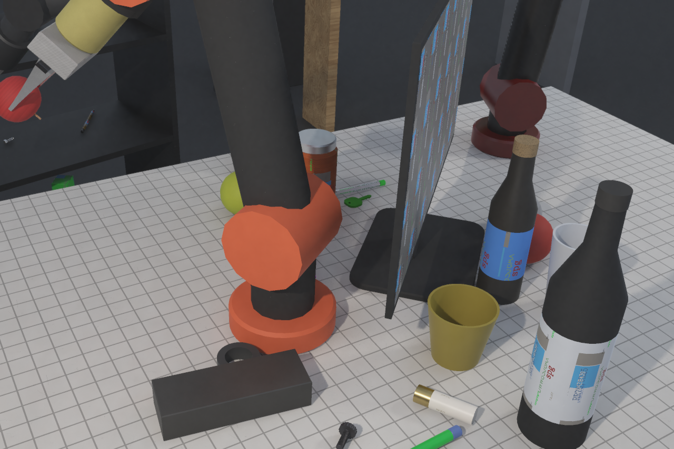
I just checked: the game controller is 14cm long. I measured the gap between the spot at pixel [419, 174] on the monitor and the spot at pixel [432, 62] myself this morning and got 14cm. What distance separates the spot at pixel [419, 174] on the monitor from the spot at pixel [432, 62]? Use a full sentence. A straight line from the spot at pixel [419, 174] on the monitor to the spot at pixel [432, 62] would be 14cm long.
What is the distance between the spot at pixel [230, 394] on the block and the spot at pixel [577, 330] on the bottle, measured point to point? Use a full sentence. Between the spot at pixel [230, 394] on the block and the spot at pixel [577, 330] on the bottle, the distance is 37cm.
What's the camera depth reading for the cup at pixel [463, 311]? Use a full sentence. The depth of the cup at pixel [463, 311] is 96cm.
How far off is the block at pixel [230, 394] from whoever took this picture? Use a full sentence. The camera is separated from the block at pixel [230, 394] by 83cm.
